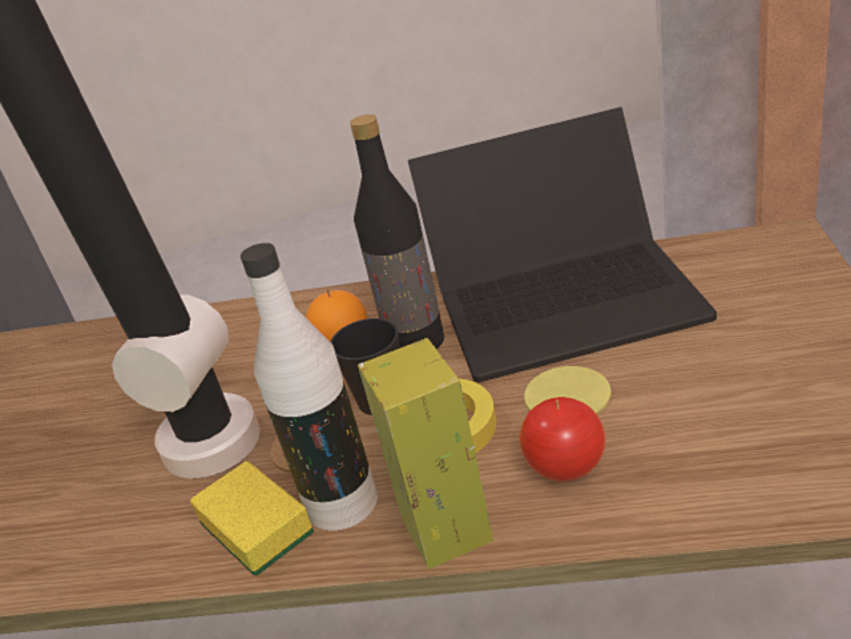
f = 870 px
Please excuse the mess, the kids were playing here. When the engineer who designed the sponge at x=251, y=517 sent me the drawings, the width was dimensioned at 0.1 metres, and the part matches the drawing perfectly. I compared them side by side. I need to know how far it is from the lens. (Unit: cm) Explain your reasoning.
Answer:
Actual span ≈ 10.0 cm, as given
Edges: (222, 545), (280, 487)
Span in the image = √((280 - 222)² + (545 - 487)²) = 82 px
Distance = focal length × actual span / span in the image = 870 × 10.0 / 82 = 106.1 cm
